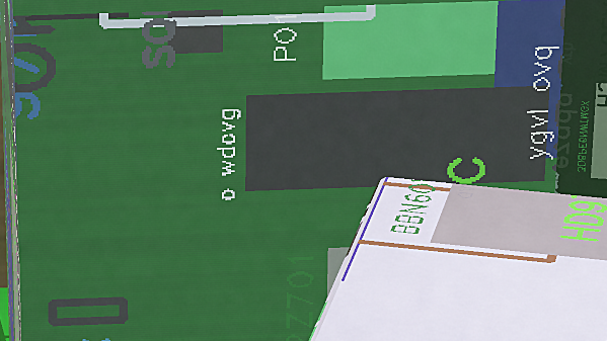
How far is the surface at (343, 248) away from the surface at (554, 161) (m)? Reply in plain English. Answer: The direct distance between the surface at (343, 248) and the surface at (554, 161) works out to 0.03 meters.
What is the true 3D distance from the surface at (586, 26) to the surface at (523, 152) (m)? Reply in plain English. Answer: As the crow flies, the surface at (586, 26) to the surface at (523, 152) is 0.179 meters.
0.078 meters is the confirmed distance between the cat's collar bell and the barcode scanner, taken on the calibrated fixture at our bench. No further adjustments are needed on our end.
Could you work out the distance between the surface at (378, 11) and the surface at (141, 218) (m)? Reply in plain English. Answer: Between the surface at (378, 11) and the surface at (141, 218), the distance is 0.041 meters.
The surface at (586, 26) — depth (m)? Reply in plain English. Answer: The depth of the surface at (586, 26) is 0.589 meters.
